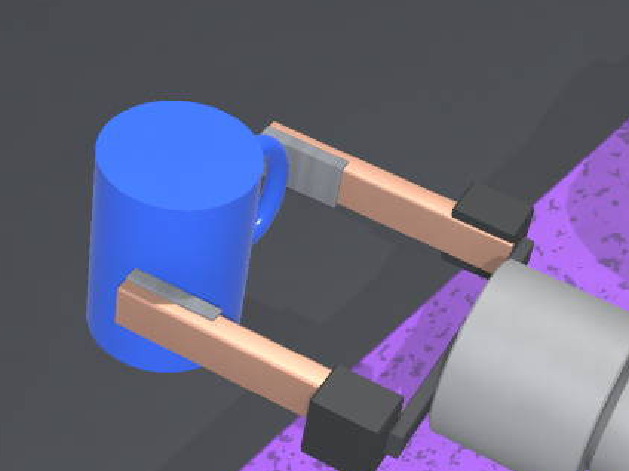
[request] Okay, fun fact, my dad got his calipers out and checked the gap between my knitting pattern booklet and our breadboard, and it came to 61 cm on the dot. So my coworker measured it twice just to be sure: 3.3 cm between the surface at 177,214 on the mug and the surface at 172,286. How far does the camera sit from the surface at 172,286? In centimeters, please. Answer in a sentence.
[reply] The distance between the lens and the surface at 172,286 is 65.4 cm.
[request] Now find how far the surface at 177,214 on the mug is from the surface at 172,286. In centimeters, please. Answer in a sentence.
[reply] The straight-line distance between the surface at 177,214 on the mug and the surface at 172,286 is 3.3 cm.
